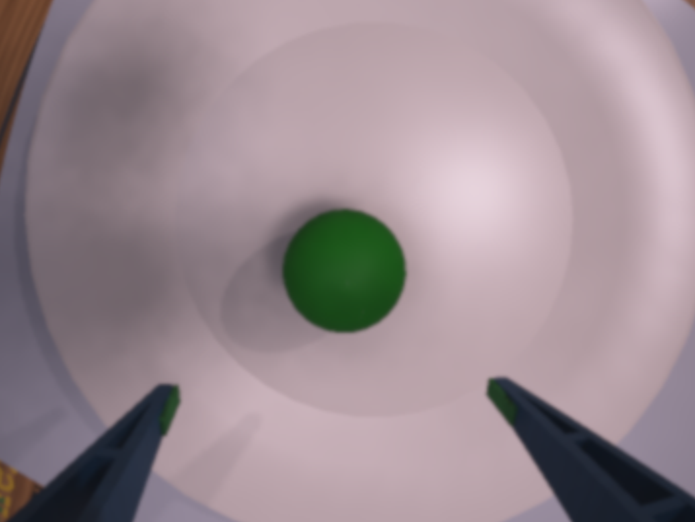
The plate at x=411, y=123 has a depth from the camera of 16.6 cm.
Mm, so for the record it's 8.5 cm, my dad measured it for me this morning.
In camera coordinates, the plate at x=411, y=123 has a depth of 8.5 cm.
